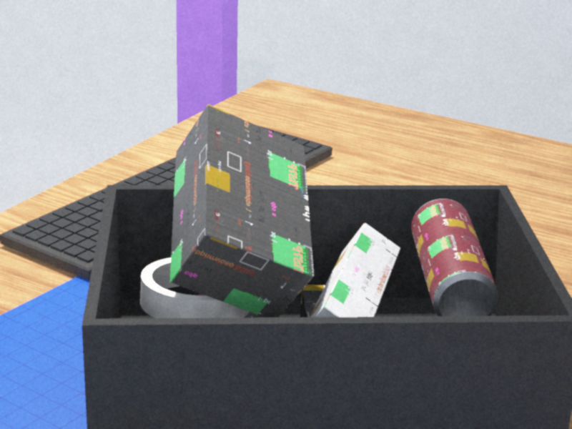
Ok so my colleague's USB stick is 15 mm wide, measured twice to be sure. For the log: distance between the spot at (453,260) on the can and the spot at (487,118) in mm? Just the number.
2825
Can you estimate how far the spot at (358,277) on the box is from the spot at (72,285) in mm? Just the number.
327
